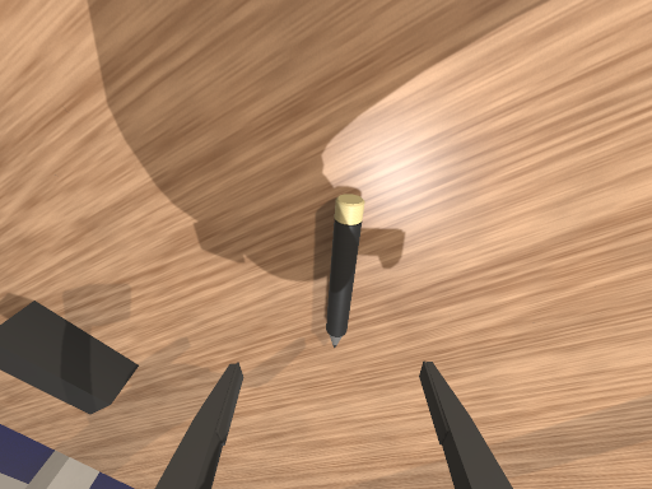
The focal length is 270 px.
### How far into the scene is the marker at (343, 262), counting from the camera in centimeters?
15.4 cm

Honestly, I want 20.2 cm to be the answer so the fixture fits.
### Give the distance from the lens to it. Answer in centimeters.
15.4 cm

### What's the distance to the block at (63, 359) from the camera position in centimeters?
21 cm

